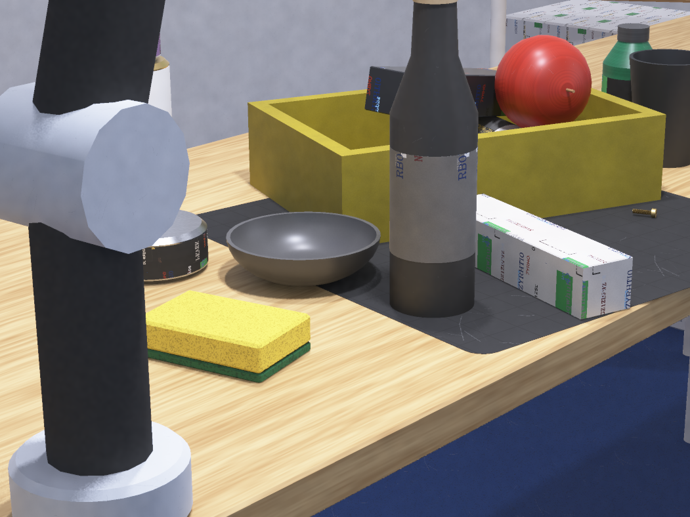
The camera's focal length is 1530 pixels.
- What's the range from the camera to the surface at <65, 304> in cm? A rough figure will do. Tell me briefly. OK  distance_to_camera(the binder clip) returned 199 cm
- Its depth is about 73 cm.
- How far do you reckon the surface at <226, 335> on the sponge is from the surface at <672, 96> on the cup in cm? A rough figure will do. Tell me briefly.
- That's roughly 59 cm.
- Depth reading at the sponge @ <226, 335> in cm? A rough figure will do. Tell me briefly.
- 96 cm.
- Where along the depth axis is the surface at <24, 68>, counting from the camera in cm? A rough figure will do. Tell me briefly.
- The depth is 380 cm.
